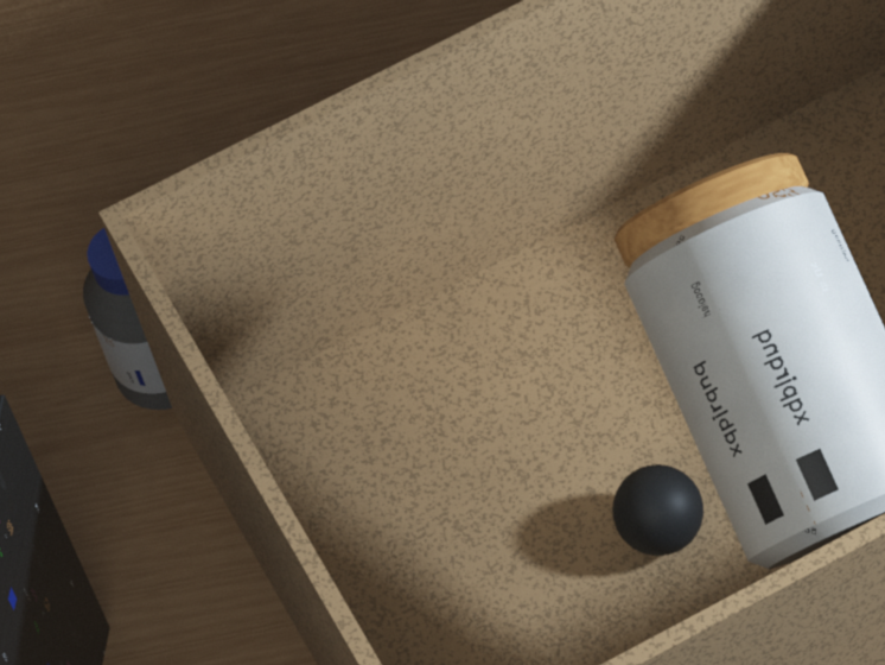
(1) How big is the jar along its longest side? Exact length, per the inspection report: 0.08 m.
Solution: 0.08 m
